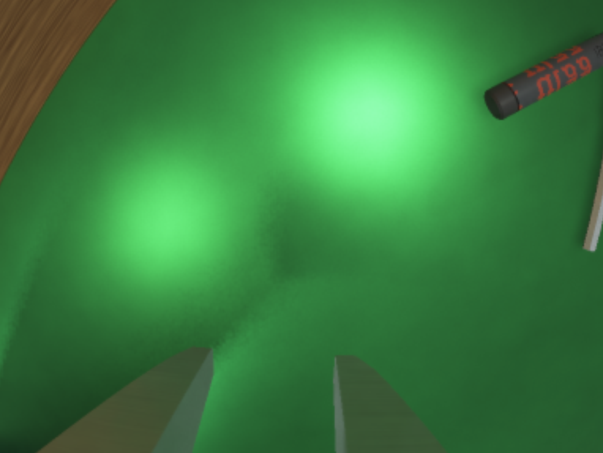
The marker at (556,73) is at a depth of 0.134 m.
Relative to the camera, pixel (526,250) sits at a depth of 0.167 m.
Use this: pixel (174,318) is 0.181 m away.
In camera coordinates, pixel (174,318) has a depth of 0.181 m.
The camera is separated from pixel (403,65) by 0.149 m.
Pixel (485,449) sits 0.198 m from the camera.
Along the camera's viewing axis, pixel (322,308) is 0.177 m out.
